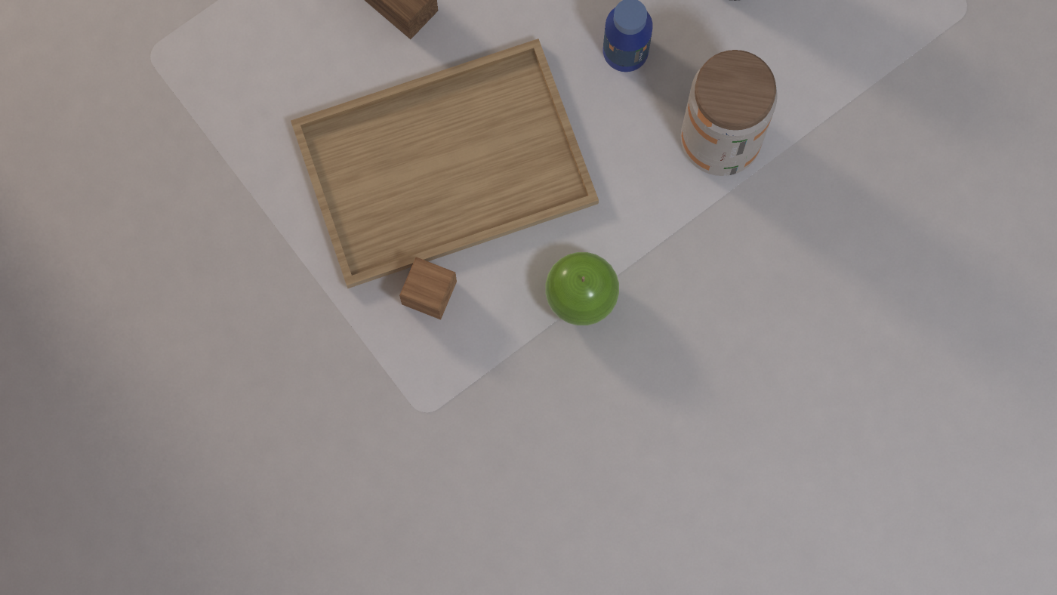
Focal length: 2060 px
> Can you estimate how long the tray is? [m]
0.24
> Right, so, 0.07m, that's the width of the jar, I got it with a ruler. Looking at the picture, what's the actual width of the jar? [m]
0.07
